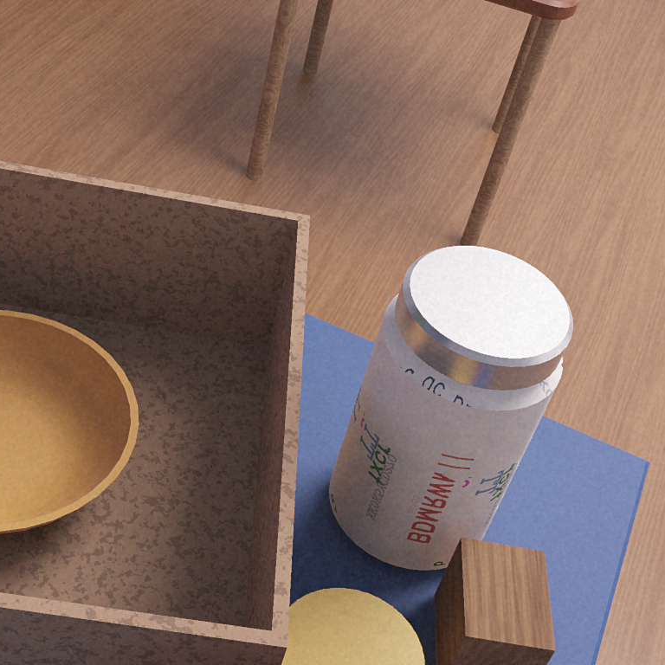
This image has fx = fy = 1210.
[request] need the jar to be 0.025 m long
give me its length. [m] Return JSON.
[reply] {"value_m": 0.124}
